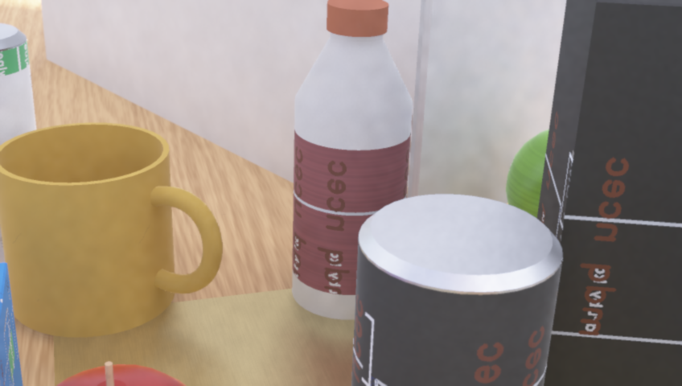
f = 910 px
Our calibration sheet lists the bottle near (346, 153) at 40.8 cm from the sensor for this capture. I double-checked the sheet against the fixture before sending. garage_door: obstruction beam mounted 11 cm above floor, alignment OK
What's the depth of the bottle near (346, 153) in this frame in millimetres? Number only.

408

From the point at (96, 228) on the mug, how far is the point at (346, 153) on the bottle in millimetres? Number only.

115

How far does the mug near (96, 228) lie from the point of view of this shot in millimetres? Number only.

401

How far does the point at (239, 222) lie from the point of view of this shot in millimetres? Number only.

543

